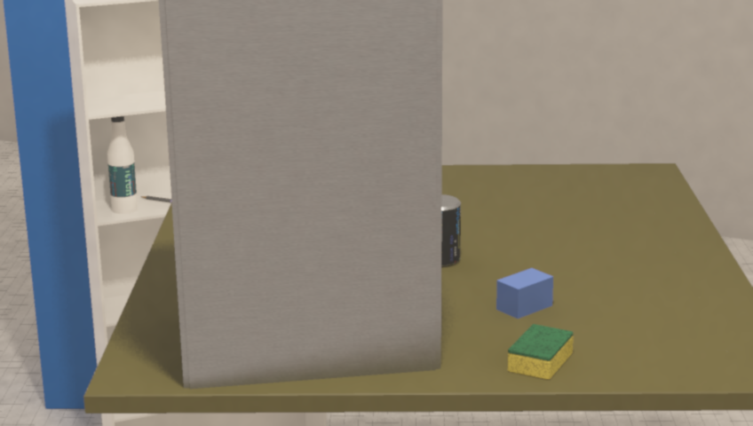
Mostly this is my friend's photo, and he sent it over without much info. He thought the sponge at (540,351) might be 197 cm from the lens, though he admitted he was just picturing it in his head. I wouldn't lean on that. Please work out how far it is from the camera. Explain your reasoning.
True size: about 8.8 cm
Opposite edges: (511, 345), (568, 357)
Apparent size = sqrt((568 - 511)^2 + (357 - 345)^2) = 58 px
Focal length: about 1390 px
Distance = focal length * true size / apparent size = 1390 * 8.8 / 58 = 210.9 cm
